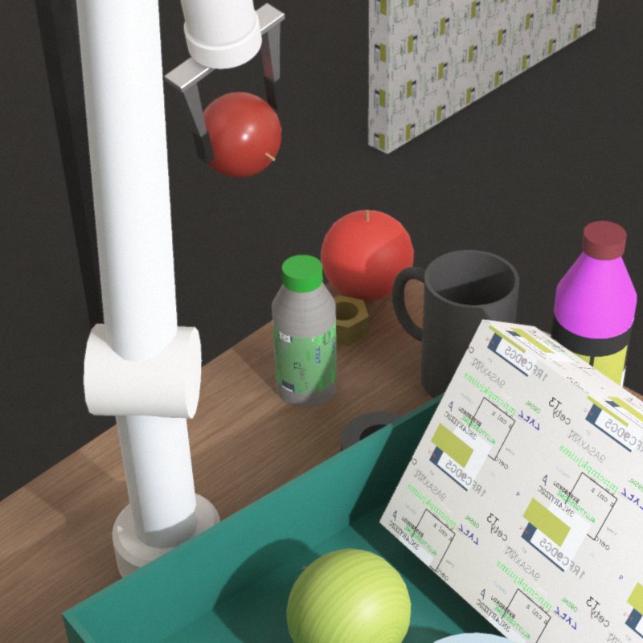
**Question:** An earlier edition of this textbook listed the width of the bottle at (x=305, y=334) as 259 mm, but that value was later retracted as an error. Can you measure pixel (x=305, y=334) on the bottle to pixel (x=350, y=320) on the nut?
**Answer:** 106 mm

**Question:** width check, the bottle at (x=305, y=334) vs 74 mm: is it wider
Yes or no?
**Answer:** no

